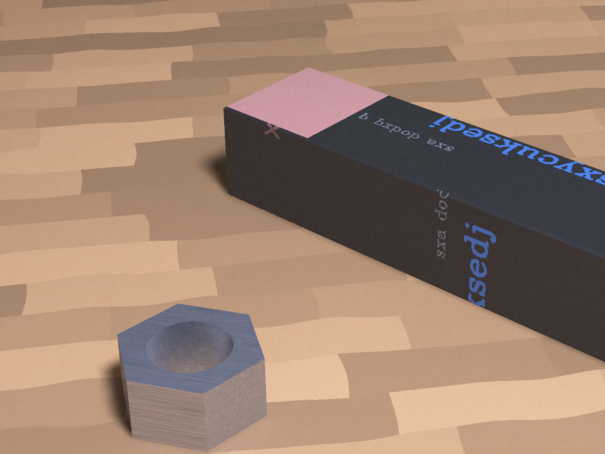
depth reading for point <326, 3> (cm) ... 65
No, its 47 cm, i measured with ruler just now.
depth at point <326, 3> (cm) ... 47
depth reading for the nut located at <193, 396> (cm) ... 26
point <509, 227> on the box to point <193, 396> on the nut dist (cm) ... 8
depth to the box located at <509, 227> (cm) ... 29
